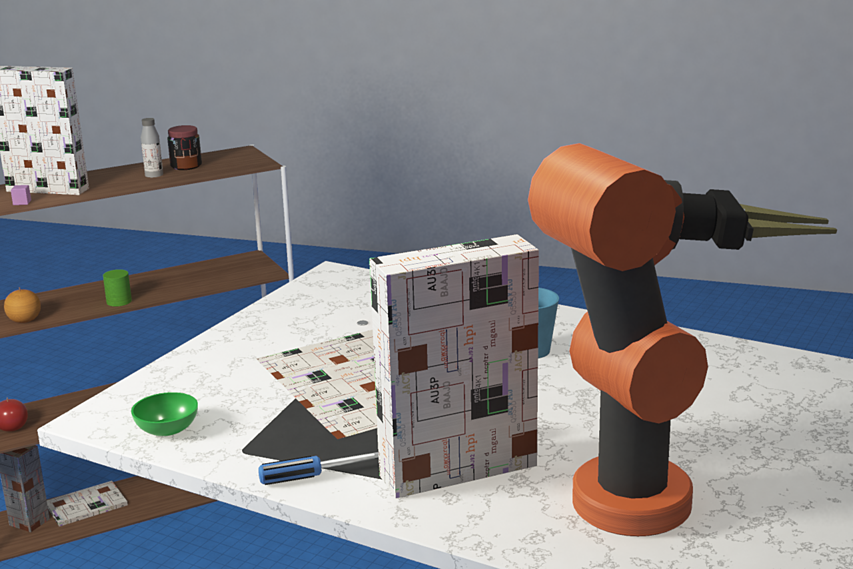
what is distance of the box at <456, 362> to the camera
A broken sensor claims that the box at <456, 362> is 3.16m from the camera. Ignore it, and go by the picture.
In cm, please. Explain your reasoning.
Physical span ~ 30.3 cm
Edges: (453, 245), (464, 482)
Span in pixels = sqrt((464 - 453)**2 + (482 - 245)**2) = 237 px
Focal length ~ 1250 px
Distance from the camera = focal length * physical span / span in pixels = 1250 * 30.3 / 237 = 159.8 cm
